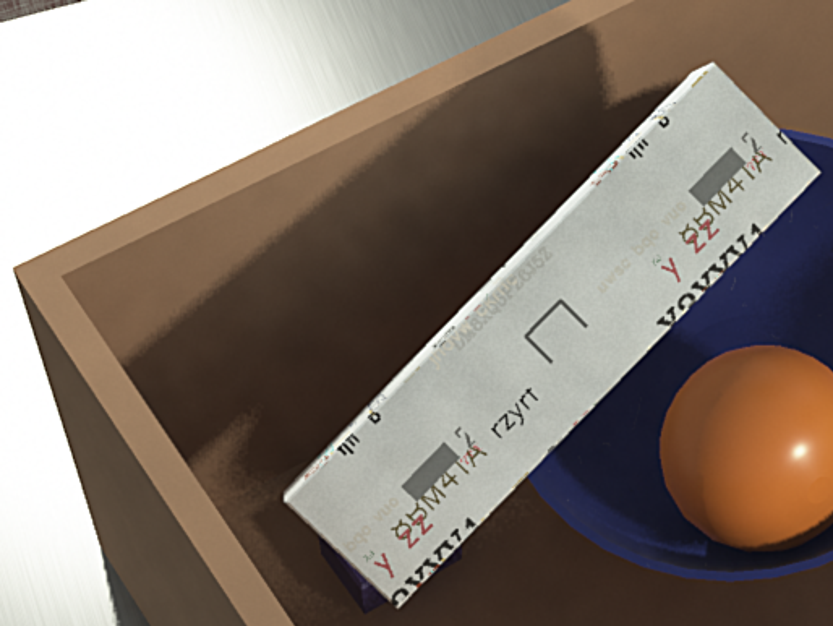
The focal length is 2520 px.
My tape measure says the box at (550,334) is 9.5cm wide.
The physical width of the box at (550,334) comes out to 9.5cm.
